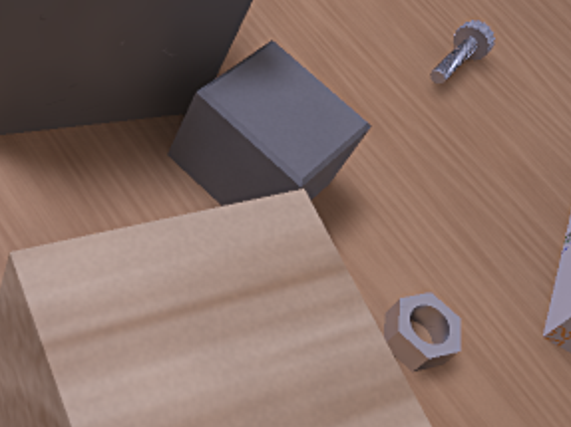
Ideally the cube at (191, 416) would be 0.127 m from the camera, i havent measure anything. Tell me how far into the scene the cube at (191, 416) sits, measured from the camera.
about 0.113 m

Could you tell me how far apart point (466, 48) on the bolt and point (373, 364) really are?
about 0.128 m

